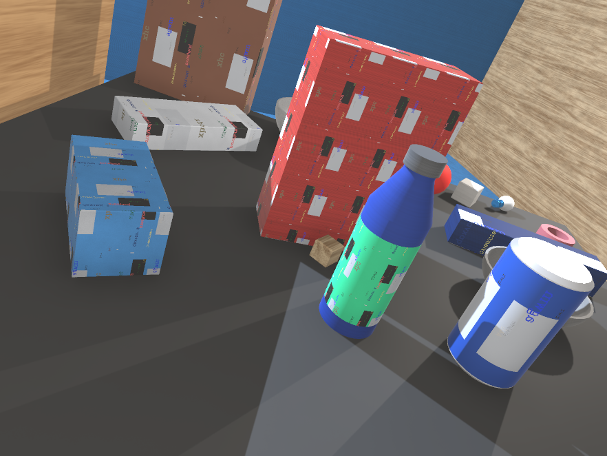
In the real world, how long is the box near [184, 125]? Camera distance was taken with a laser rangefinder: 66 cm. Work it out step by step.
Distance from the camera ≈ 66.0 cm (your figure)
Opposite edges: (112, 121), (261, 132)
Size in pixels = √((261 − 112)² + (132 − 121)²) = 149 px
Focal length ≈ 470 px
True size = distance from the camera × size in pixels / focal length = 66.0 × 149 / 470 = 20.9 cm
